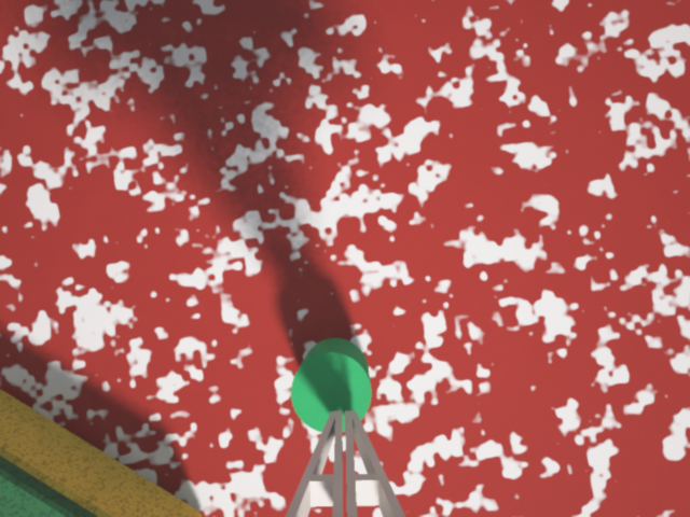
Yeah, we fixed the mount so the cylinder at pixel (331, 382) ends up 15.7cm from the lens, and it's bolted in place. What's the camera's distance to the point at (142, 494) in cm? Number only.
17.9
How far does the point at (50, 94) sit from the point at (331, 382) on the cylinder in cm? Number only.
20.7
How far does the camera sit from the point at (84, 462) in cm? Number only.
17.8
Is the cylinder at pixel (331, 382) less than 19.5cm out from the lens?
yes
